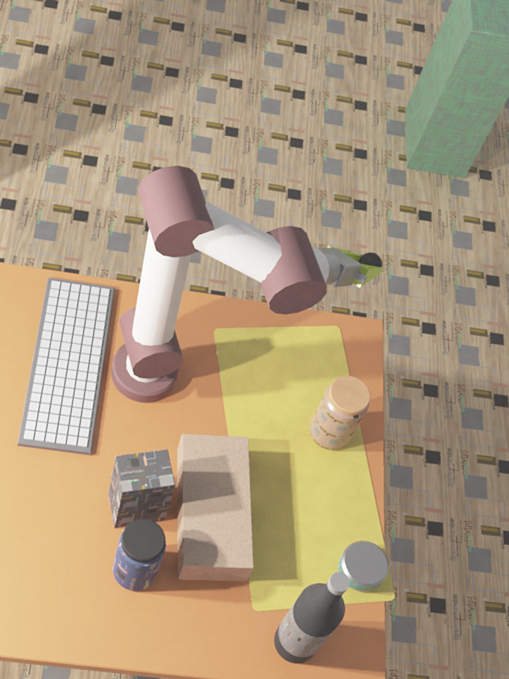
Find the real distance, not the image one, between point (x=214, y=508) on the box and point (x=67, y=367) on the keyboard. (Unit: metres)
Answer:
Around 0.39 m
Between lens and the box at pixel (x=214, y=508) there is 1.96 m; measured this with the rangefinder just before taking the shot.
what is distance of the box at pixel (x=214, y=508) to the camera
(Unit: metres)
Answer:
1.96 m
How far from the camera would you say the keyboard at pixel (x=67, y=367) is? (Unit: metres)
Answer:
Around 2.11 m
